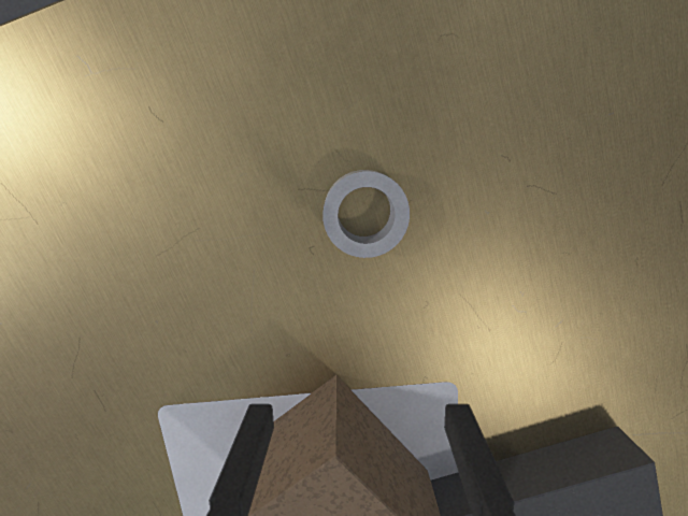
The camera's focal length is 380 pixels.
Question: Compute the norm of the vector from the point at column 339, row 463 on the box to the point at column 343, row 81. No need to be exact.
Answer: about 20 cm

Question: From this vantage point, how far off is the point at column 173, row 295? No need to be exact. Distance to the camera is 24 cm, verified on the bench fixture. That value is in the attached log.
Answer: 24 cm

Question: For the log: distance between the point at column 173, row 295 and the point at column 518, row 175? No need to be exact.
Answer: about 22 cm

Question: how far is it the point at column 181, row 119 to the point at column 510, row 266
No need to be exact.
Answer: about 21 cm

